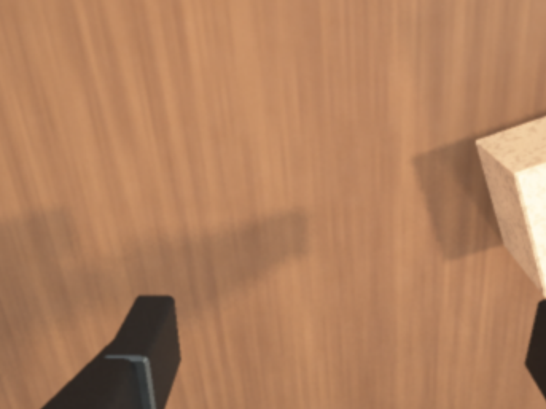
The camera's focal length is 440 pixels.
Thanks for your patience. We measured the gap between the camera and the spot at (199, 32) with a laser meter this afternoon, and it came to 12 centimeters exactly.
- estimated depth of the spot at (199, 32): 12 centimeters.
